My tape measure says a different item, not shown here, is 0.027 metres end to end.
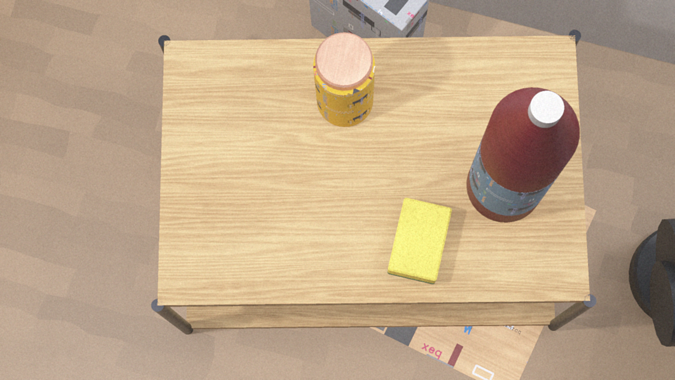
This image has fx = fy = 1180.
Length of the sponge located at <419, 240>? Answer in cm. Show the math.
Depth ≈ 132.1 cm
Edges: (411, 278), (428, 202)
Size in the image = √((428 - 411)² + (278 - 202)²) = 78 px
Real size = depth · size in the image / focal length = 132.1 · 78 / 1180 = 8.7 cm
